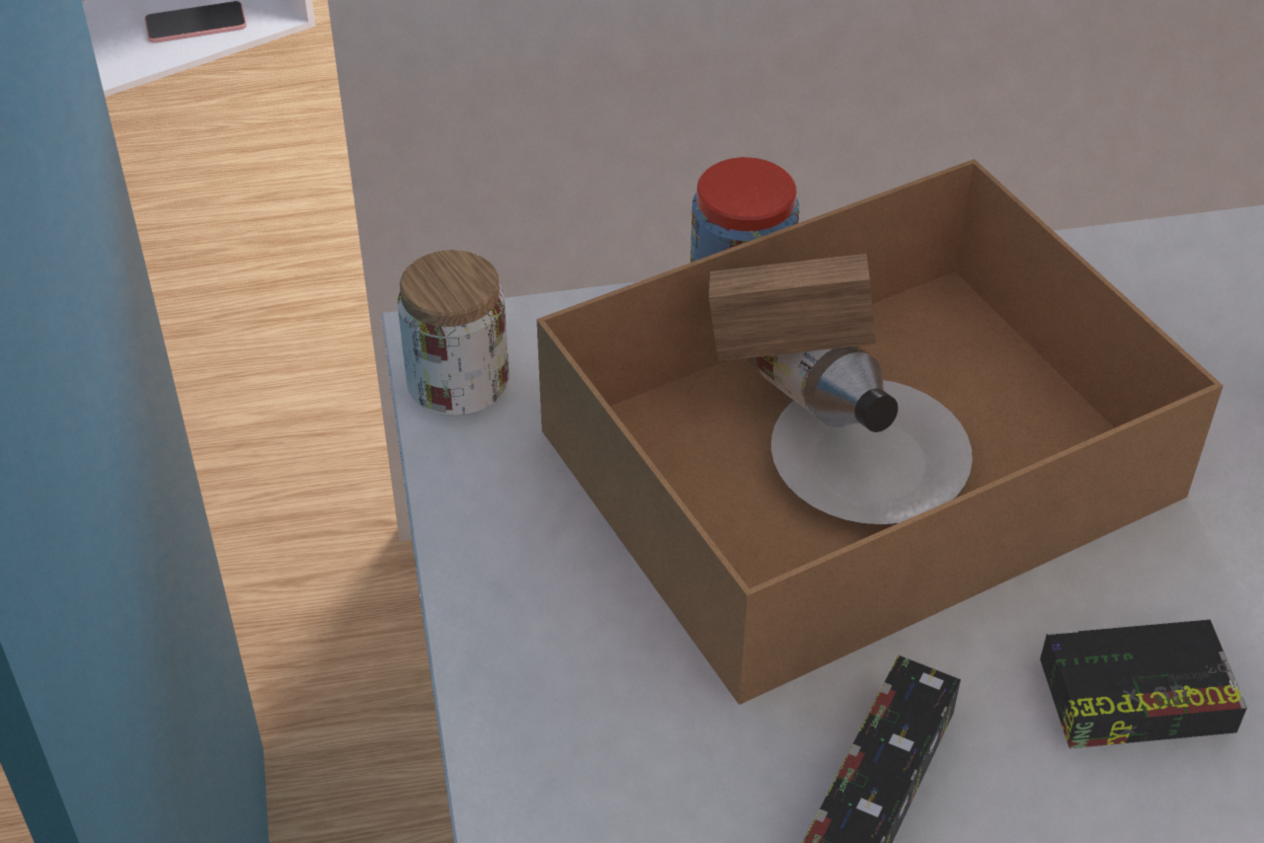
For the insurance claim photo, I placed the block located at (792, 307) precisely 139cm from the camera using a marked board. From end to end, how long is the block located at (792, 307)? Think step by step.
Depth = 139.0 cm, as given
Opposite edges: (712, 315), (871, 298)
Span in pixels = √((871 − 712)² + (315 − 298)²) = 160 px
Focal length ≈ 1870 px
True span = depth × span in pixels ÷ focal length = 139.0 × 160 ÷ 1870 = 11.9 cm
